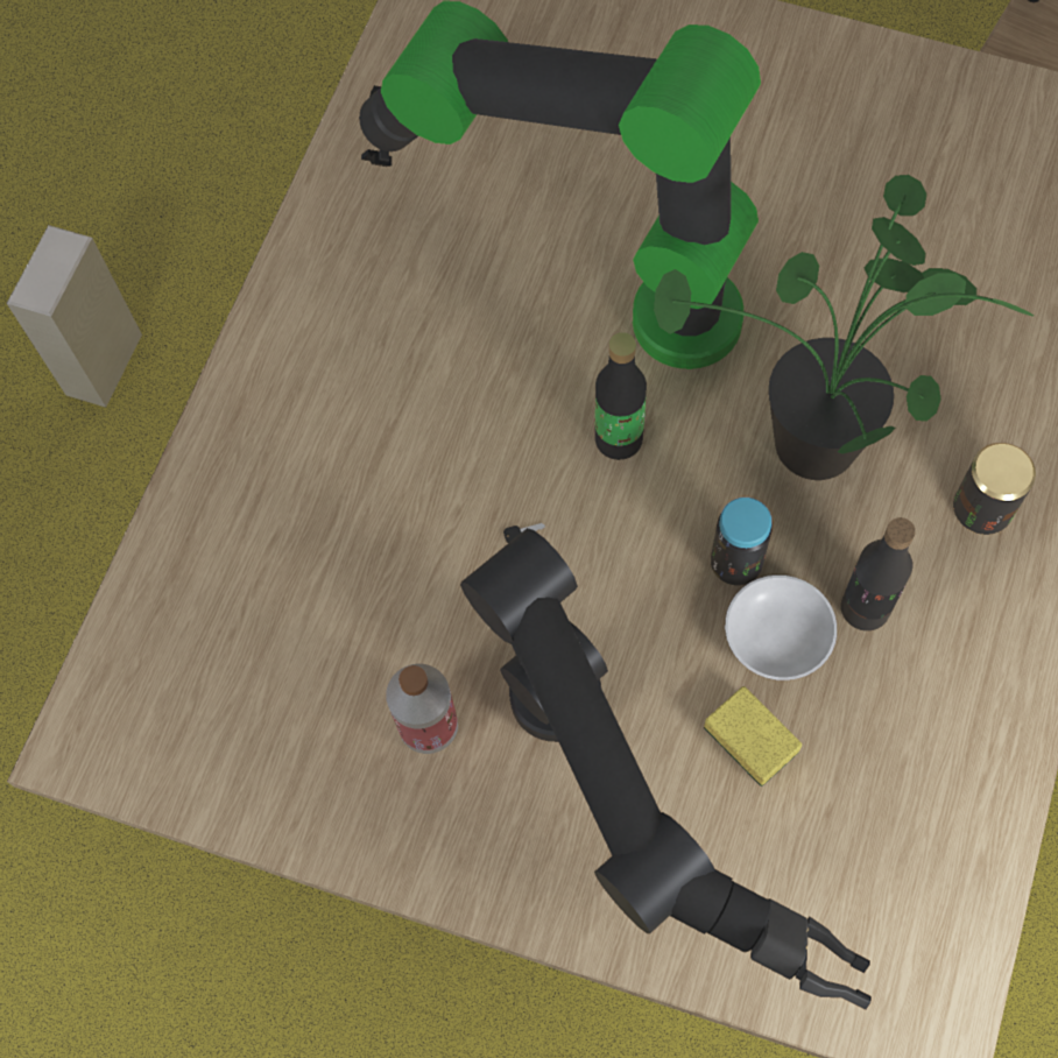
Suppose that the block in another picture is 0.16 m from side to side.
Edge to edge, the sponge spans 0.07 m.
